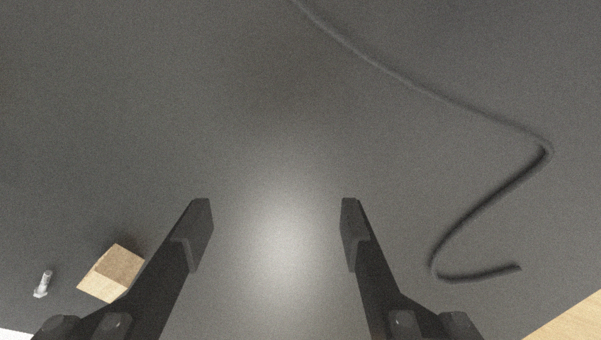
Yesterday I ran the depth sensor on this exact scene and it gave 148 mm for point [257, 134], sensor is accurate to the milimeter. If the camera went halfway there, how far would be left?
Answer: 74 mm
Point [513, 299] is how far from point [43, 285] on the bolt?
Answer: 367 mm
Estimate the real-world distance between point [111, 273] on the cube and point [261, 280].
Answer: 99 mm
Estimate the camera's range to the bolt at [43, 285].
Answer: 199 mm
